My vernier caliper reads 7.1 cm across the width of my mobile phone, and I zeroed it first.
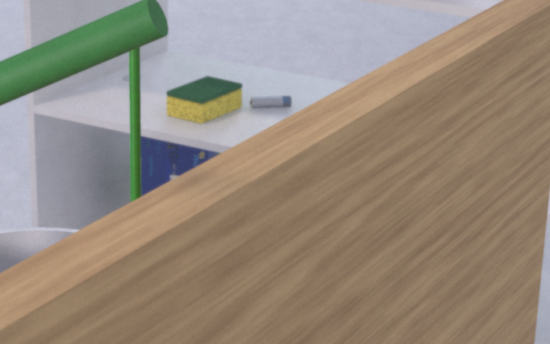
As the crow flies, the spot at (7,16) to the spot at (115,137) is 283.4 cm.
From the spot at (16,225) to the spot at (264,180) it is 263.9 cm.
